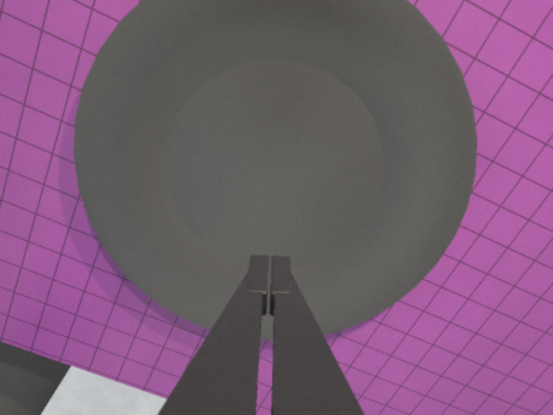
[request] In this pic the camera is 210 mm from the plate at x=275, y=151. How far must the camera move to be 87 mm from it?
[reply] That comes to 123 mm.
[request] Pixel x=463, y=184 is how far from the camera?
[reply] 205 mm.
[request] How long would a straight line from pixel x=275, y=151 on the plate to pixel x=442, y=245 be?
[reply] Straight line: 97 mm.
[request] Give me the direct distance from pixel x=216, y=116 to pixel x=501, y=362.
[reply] 224 mm
